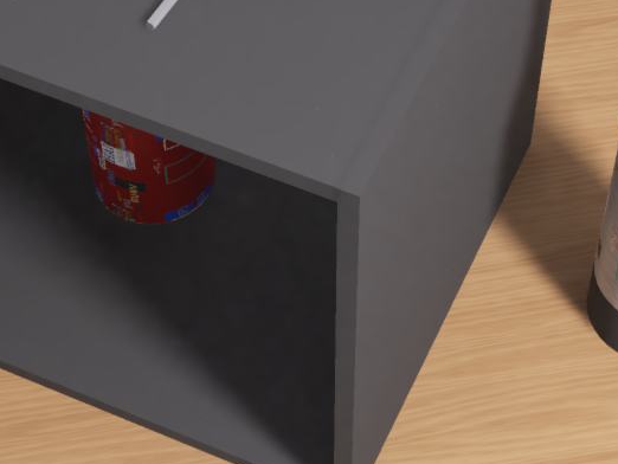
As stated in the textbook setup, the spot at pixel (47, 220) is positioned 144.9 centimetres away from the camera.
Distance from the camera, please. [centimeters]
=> 144.9 centimetres
